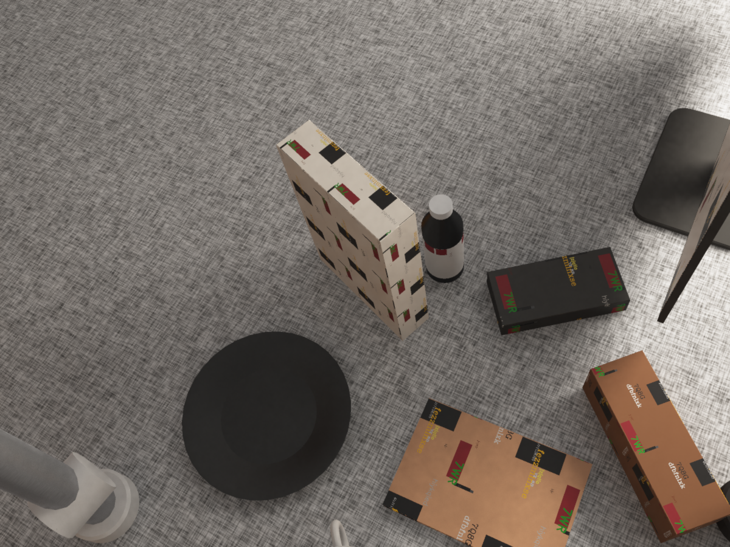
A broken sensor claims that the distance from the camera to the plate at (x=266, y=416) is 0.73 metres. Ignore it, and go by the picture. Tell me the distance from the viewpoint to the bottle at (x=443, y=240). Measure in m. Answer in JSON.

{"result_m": 0.949}

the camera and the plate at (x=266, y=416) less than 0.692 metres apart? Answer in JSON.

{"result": false}

